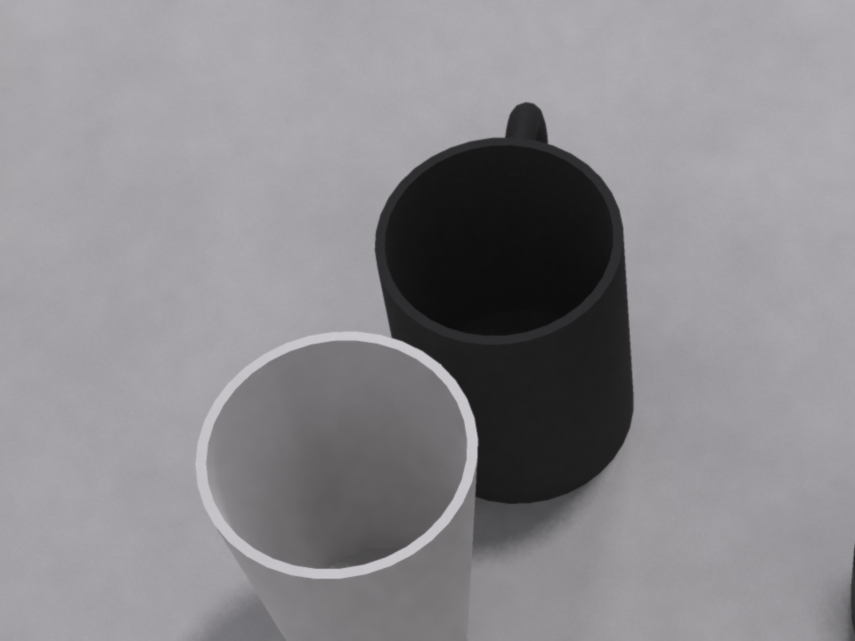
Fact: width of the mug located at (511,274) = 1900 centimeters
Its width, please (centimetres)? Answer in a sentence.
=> Roughly 6.5 centimeters. The 1900 centimeters figure must have the wrong number or unit.
